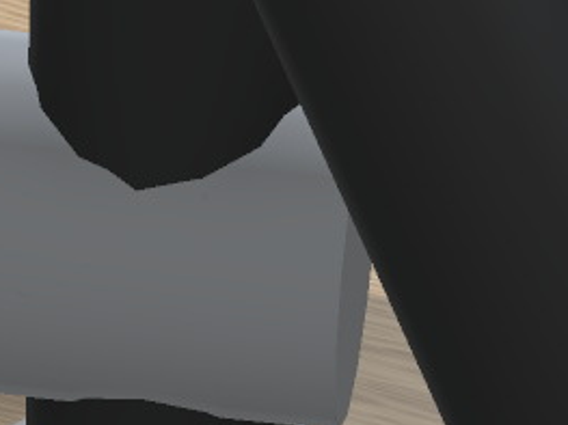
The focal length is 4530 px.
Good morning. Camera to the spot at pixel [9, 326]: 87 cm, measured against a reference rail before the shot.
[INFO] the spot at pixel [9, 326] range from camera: 87 cm
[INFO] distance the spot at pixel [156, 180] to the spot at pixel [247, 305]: 3 cm
